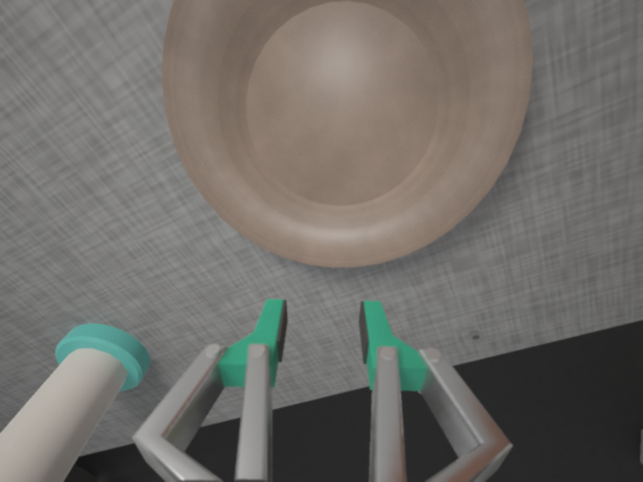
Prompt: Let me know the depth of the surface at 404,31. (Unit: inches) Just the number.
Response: 7.3

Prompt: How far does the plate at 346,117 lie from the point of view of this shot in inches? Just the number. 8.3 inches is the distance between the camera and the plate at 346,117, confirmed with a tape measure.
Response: 8.3

